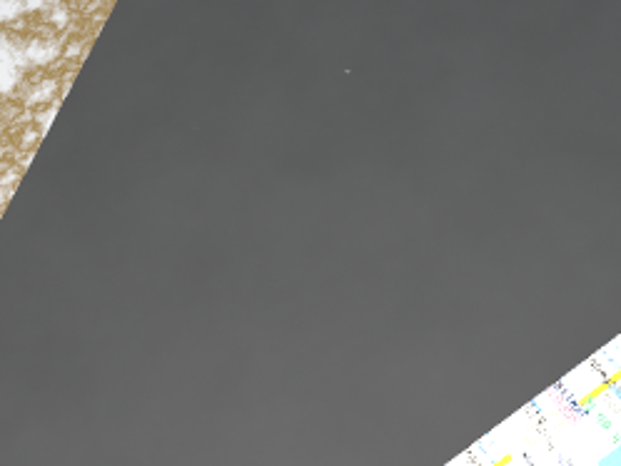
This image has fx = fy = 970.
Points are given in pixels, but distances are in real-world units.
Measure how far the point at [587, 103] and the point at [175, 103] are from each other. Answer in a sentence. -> It's about 221 mm.
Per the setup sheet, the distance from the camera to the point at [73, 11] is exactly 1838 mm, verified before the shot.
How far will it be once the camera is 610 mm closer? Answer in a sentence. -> Going by the figure you gave, it's 1228 mm.
